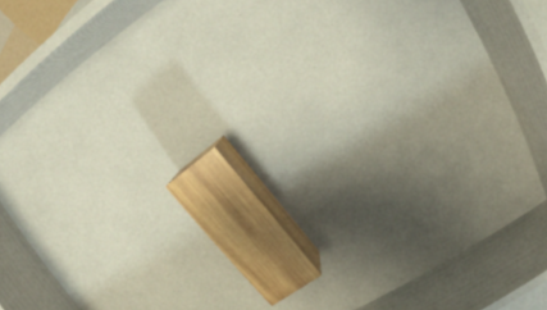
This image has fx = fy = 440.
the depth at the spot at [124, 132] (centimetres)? 20 cm.
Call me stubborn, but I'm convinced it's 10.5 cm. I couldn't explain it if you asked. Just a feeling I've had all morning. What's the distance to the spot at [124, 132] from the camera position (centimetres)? 20 cm.
